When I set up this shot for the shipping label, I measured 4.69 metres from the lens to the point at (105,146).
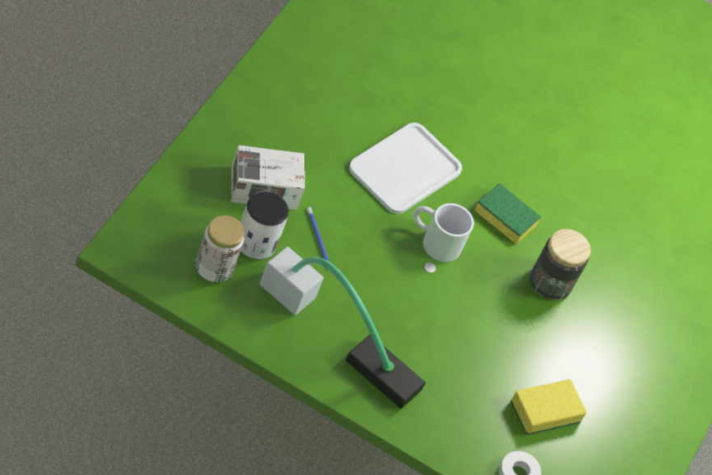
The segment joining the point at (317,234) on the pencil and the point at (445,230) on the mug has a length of 0.24 metres.
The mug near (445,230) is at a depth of 3.89 metres.
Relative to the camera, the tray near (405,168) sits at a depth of 3.96 metres.
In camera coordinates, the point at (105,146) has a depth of 4.69 metres.
